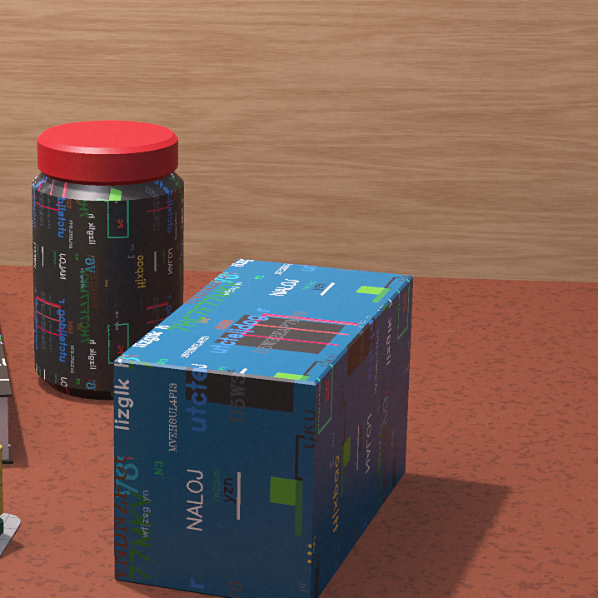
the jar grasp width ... 6 centimetres
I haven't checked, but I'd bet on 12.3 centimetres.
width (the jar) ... 6 centimetres
